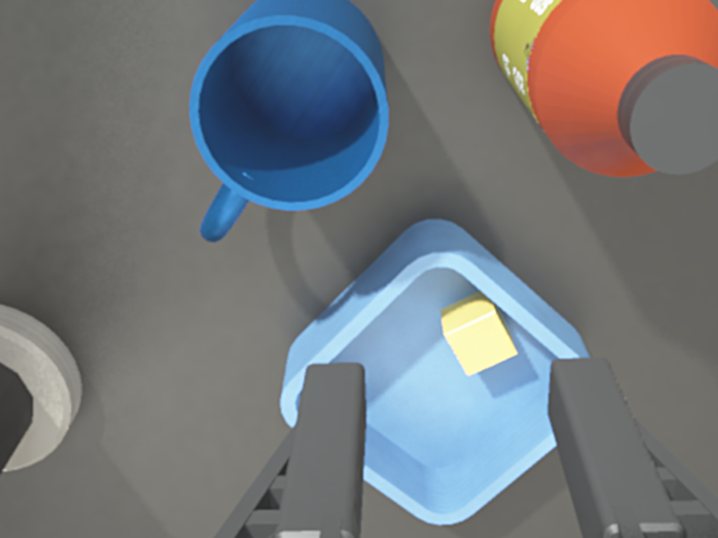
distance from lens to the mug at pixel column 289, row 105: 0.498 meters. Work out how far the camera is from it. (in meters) 0.498 meters.
